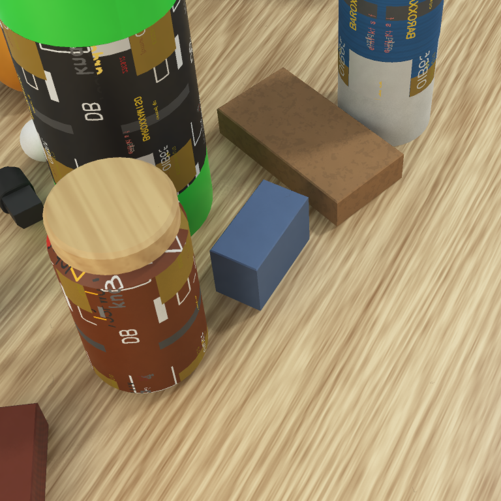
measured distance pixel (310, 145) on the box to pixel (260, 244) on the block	9.3 centimetres
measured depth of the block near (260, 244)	50.4 centimetres
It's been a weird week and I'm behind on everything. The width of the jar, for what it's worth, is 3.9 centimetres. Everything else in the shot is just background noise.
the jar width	3.9 centimetres
